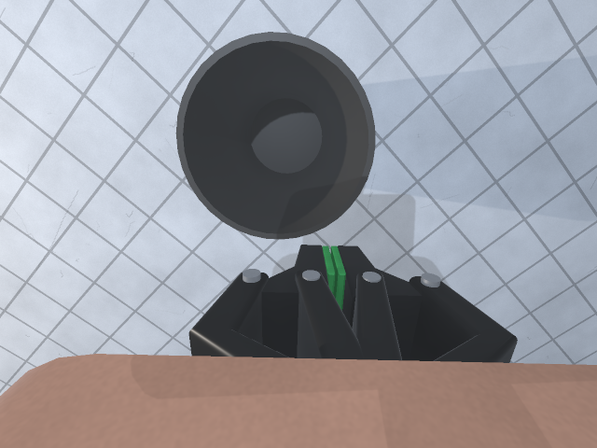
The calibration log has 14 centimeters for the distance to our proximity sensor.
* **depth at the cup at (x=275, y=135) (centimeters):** 21.5
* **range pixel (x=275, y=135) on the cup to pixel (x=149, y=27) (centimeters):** 11.3
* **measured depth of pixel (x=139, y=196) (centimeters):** 23.6
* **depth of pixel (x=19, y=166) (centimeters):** 22.8
